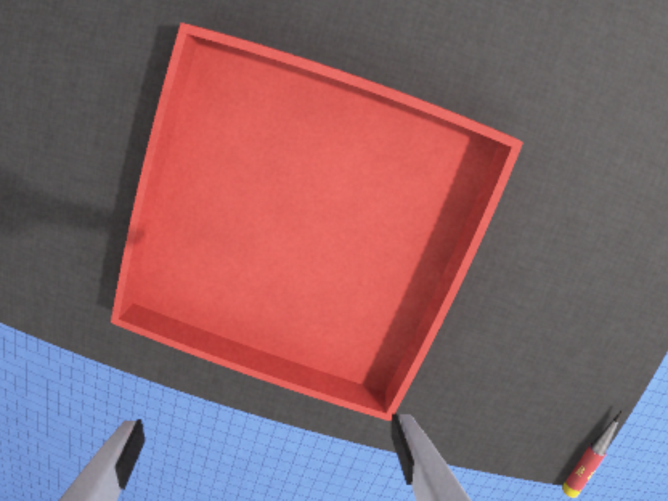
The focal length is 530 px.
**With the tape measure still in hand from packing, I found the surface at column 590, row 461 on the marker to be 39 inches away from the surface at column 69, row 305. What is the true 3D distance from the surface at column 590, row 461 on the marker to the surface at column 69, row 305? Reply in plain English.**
Straight line: 39 inches.

